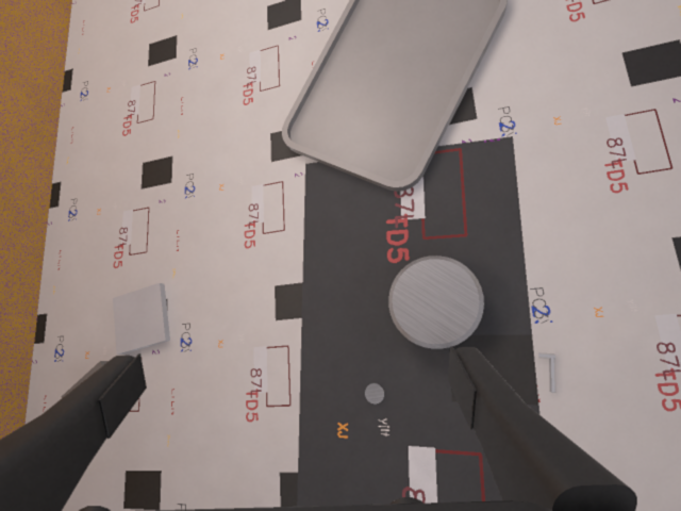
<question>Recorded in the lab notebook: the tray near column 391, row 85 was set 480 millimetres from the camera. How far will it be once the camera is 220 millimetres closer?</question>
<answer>260 millimetres.</answer>
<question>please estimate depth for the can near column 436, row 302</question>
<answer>About 380 millimetres.</answer>
